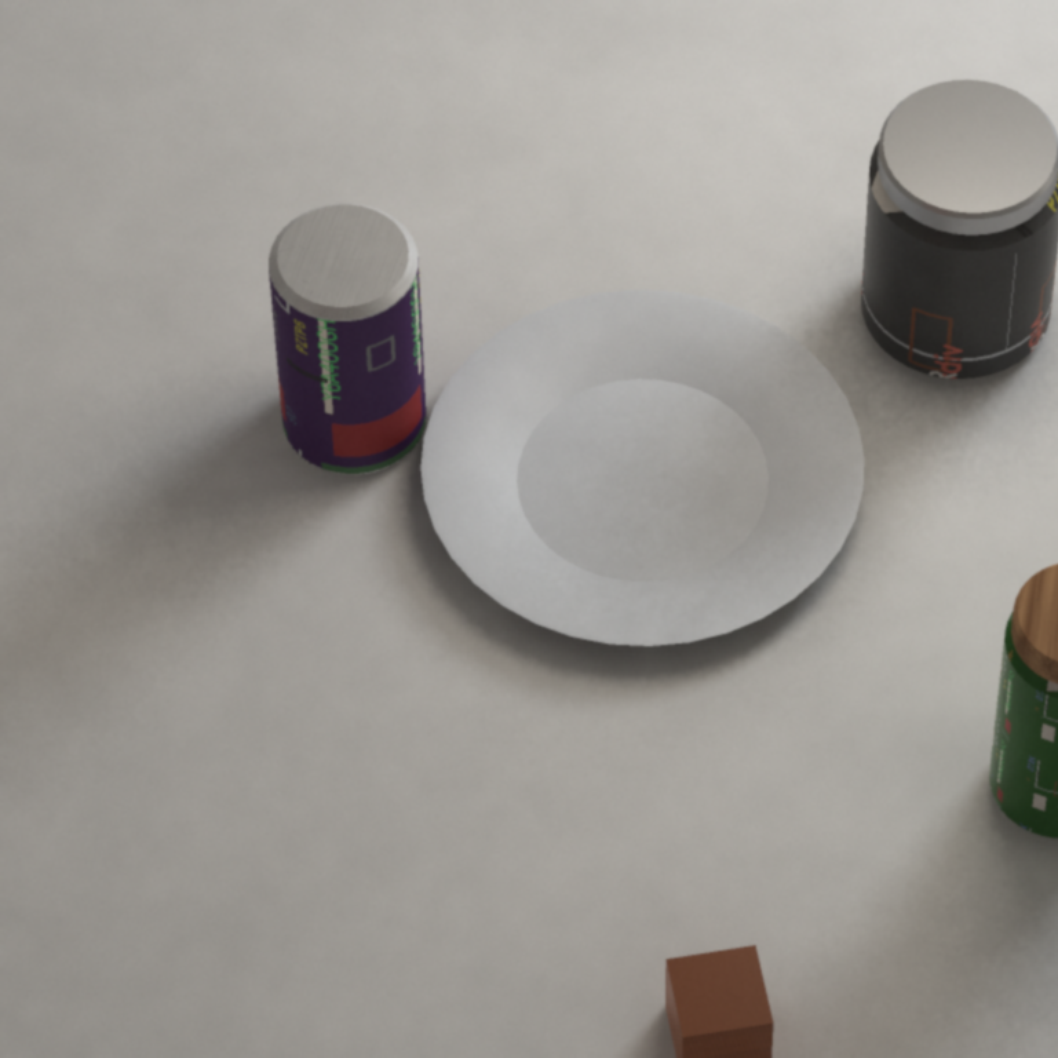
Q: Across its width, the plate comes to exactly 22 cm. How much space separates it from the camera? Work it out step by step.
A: Real size ≈ 22.0 cm (your figure)
Opposite edges: (422, 467), (863, 467)
Apparent size = 863 - 422 = 441 px
Focal length ≈ 5030 px
Depth = focal length * real size / apparent size = 5030 * 22.0 / 441 = 250.9 cm
